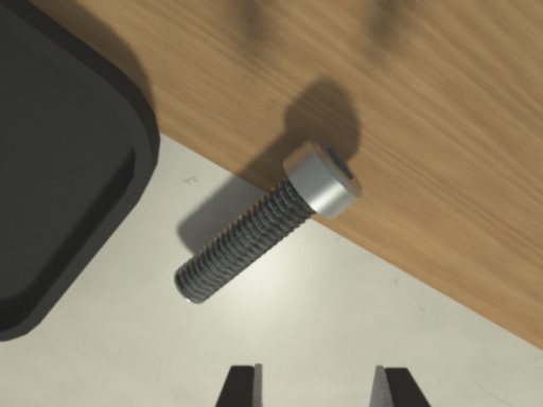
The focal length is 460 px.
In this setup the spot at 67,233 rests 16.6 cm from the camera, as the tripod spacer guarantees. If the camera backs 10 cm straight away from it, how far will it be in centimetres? 26.6 cm
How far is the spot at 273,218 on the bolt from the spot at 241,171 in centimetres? 2.3 cm
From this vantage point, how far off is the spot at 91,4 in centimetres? 13 cm
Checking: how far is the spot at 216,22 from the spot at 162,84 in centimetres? 2.5 cm
